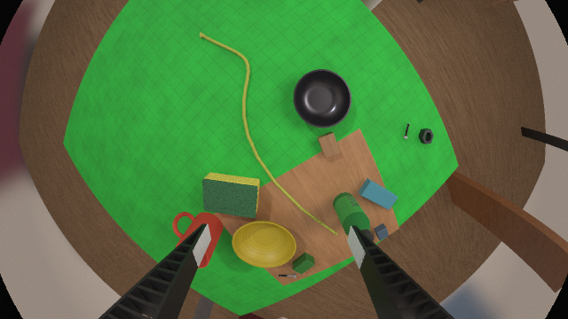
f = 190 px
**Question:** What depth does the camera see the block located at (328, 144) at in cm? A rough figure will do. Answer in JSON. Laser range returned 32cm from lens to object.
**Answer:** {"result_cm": 32}

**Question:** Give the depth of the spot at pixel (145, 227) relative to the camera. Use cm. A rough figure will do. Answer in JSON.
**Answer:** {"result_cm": 39}

